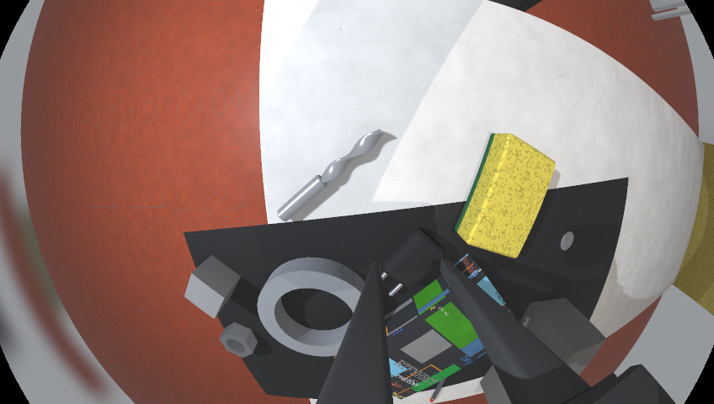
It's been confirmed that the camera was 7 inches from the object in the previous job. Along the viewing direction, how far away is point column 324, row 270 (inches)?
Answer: Around 7.4 inches.
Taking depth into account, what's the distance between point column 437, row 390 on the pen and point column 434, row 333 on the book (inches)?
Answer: It comes to 6.6 inches.
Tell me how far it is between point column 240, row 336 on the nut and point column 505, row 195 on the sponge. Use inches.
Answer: Around 11.7 inches.
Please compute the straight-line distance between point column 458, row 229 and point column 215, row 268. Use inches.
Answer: Around 9 inches, point to point.
